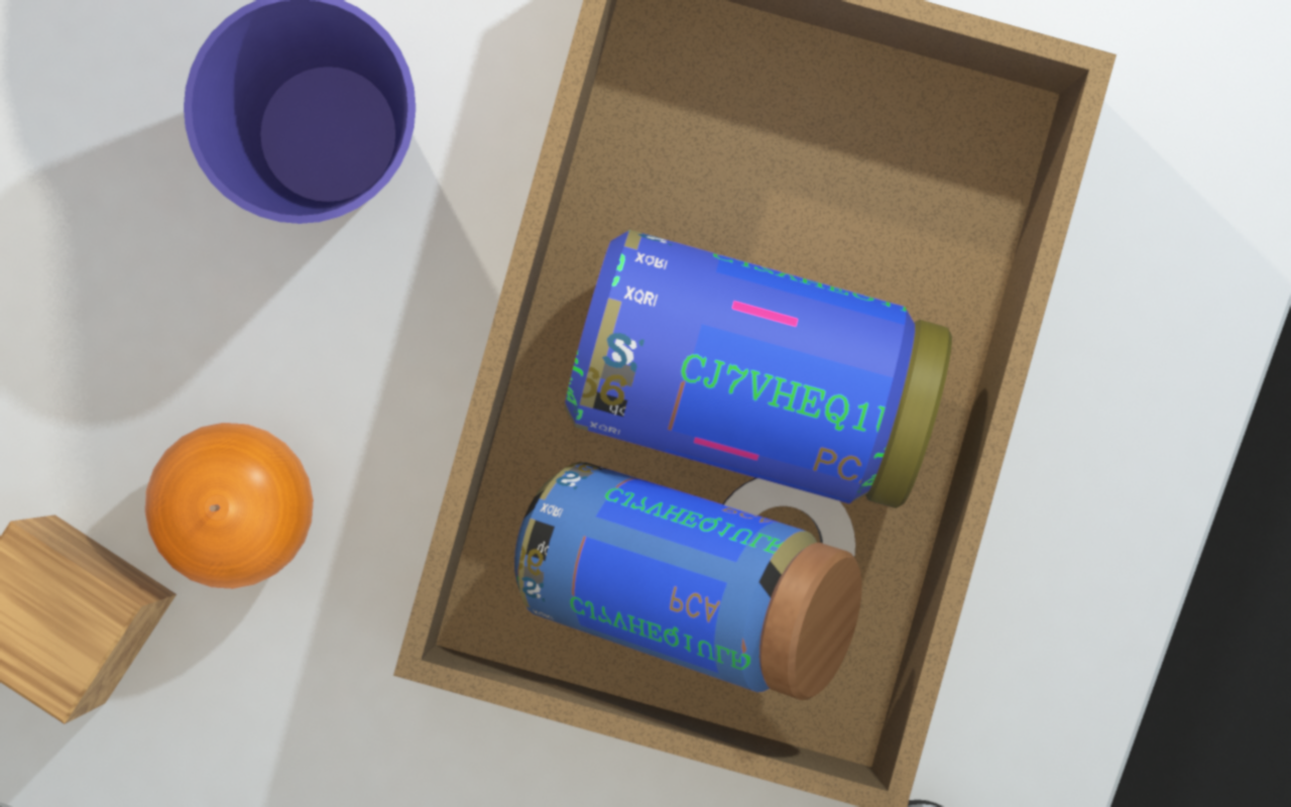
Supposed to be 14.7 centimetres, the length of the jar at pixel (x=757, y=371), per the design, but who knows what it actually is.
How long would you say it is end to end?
13.6 centimetres

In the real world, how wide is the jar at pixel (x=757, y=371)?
7.8 centimetres

